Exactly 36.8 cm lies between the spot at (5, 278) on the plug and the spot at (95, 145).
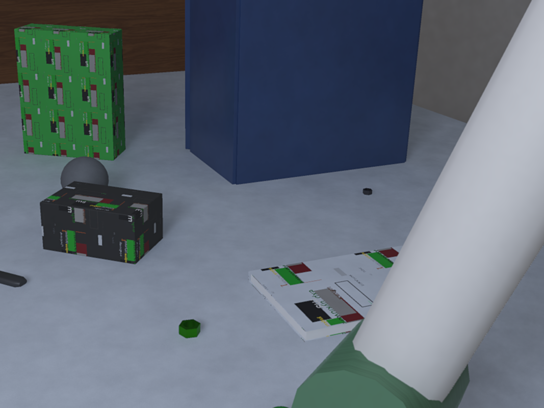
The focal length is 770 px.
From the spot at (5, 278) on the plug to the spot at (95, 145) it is 36.8 cm.
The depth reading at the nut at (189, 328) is 61.7 cm.
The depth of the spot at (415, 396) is 34.5 cm.
